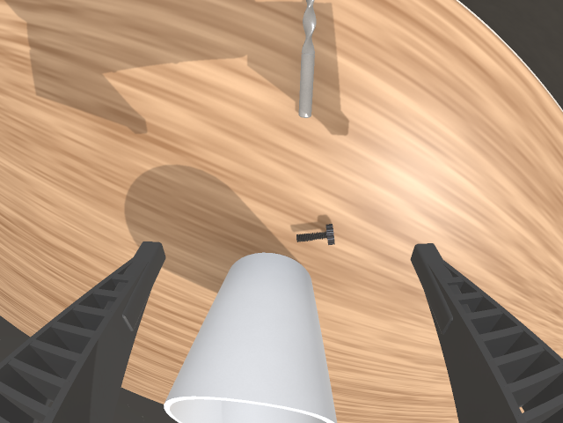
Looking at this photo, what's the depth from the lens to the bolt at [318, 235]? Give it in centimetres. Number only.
16.5
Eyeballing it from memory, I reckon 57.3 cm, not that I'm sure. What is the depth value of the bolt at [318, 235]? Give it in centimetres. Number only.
16.5
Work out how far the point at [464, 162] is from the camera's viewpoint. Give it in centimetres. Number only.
14.1
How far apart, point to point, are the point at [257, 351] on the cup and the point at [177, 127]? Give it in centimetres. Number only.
11.6
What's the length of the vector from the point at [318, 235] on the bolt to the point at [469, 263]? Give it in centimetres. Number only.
11.8
